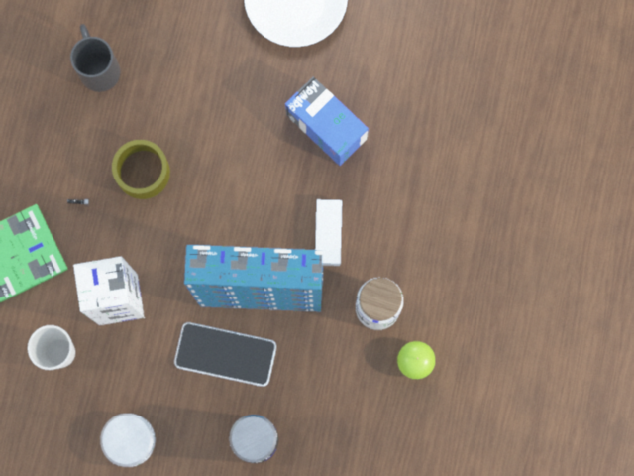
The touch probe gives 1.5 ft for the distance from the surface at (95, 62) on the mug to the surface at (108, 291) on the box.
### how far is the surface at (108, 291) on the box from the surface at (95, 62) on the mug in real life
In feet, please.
It's 1.5 ft, as stated.

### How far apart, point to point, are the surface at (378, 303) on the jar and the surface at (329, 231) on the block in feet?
I get 0.6 ft.

